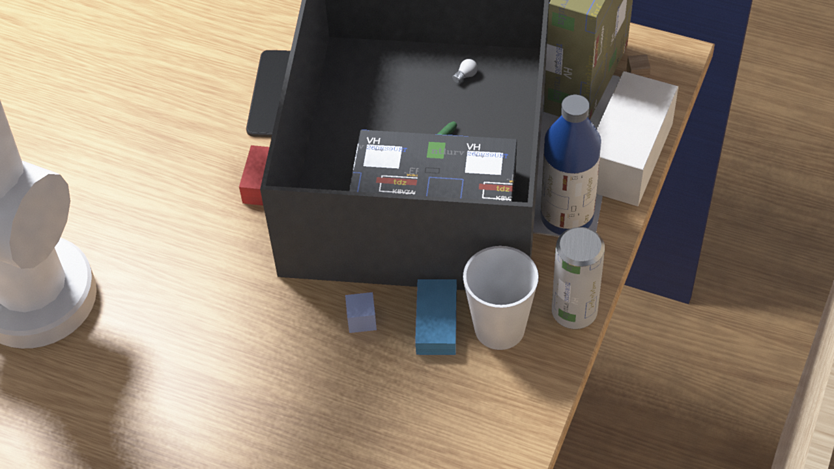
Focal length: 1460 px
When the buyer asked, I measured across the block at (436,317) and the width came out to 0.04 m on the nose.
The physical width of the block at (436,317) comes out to 0.04 m.
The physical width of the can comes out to 0.05 m.
